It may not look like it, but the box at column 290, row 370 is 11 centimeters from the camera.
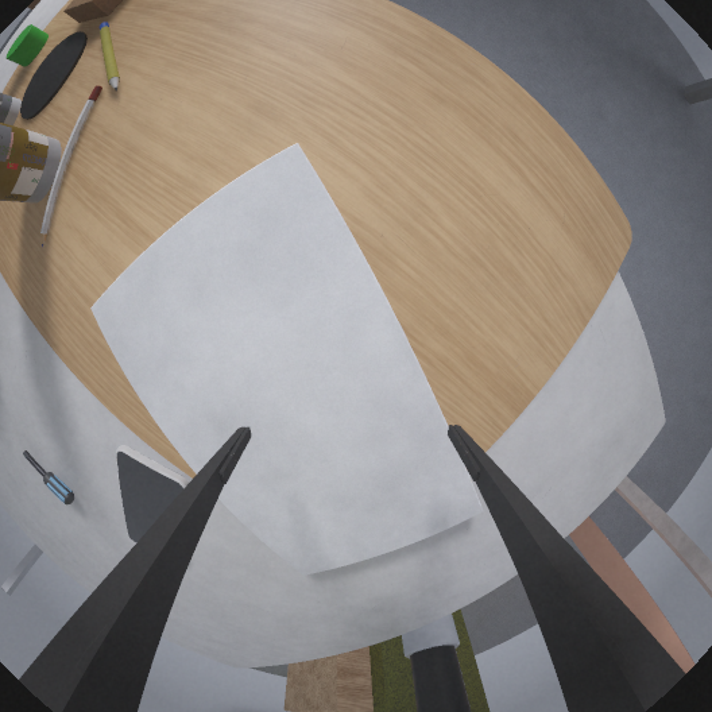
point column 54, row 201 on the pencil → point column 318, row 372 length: 19.6 centimeters
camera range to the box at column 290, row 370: 11 centimeters
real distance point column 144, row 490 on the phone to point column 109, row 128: 22.4 centimeters
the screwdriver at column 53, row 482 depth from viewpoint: 14.2 centimeters
